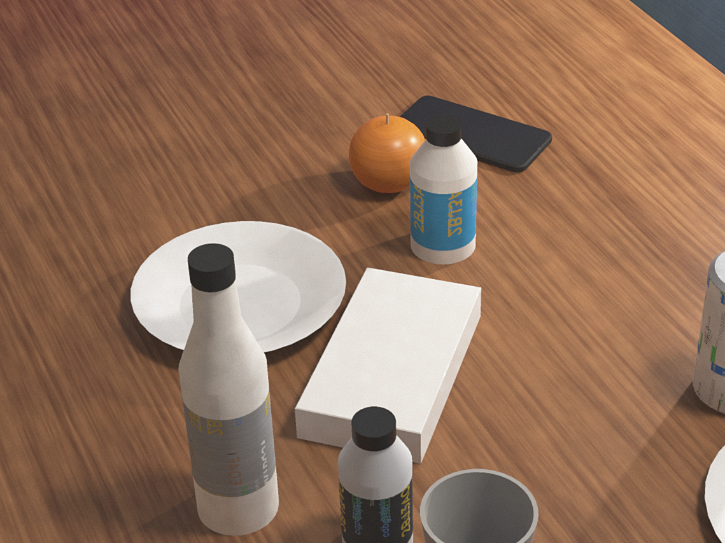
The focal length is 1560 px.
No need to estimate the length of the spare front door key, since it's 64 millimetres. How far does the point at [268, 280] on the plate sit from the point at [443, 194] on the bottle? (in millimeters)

170 millimetres.

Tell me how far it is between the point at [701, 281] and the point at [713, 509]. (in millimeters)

281 millimetres.

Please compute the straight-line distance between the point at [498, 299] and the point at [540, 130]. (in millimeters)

254 millimetres.

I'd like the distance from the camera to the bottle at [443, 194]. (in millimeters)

1319 millimetres.

